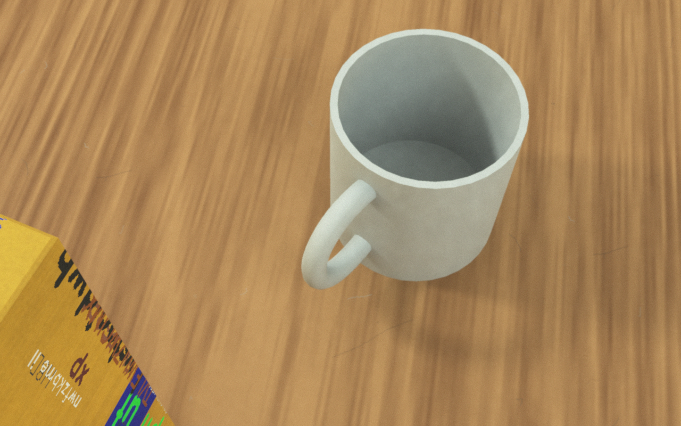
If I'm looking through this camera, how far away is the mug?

The mug sits about 398 millimeters away.

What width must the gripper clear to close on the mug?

That'd be about 72 millimeters.

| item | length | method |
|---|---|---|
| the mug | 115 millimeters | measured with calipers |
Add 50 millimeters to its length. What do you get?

Going by the figure you gave, it's 165 millimeters.

